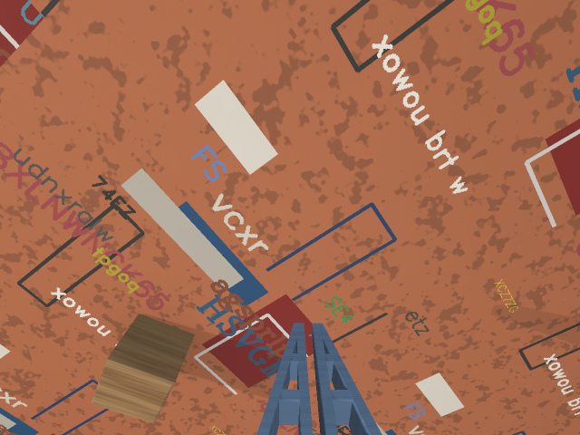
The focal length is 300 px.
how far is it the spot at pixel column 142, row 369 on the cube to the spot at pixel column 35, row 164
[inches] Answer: 4.9 inches
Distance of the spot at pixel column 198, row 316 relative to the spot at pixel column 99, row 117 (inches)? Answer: 5.1 inches
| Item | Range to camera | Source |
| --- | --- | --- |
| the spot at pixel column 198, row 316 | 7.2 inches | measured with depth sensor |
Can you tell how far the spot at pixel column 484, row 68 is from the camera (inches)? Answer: 5.1 inches
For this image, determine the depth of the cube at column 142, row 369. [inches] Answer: 6.1 inches
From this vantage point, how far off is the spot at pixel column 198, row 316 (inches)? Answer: 7.2 inches
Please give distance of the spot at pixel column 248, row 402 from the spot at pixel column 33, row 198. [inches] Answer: 7.2 inches
